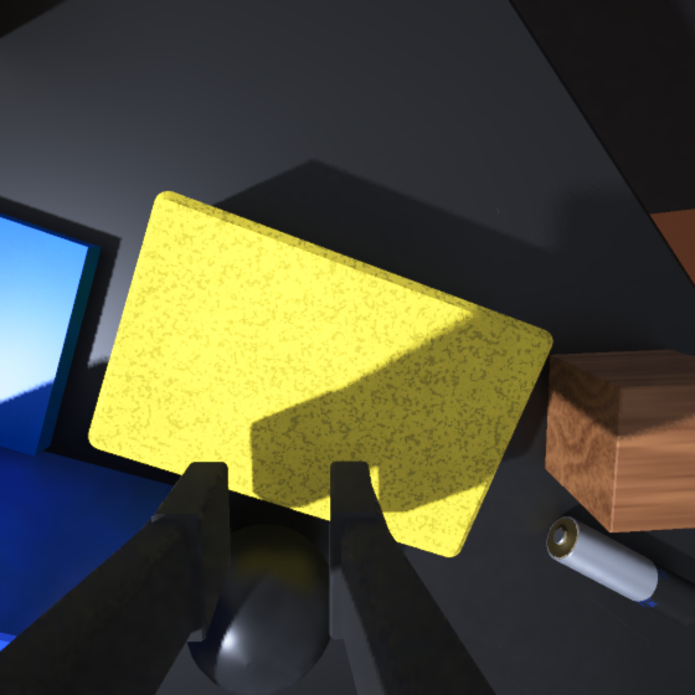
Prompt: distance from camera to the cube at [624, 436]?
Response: roughly 4.6in

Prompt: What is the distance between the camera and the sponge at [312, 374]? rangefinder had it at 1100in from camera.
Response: Roughly 4.3in. The 1100in figure must have the wrong number or unit.

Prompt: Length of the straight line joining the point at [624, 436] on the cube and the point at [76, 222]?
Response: roughly 6.1in

